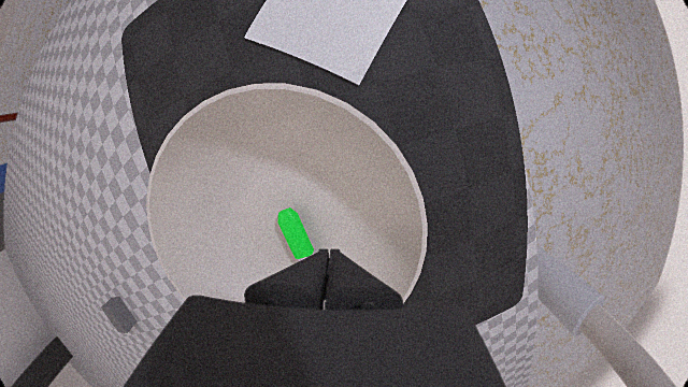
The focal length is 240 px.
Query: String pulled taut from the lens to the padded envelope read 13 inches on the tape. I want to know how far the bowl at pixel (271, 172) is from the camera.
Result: 6.9 inches
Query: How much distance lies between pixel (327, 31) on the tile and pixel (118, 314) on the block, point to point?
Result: 16.9 inches
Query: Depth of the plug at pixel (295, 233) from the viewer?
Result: 6.8 inches
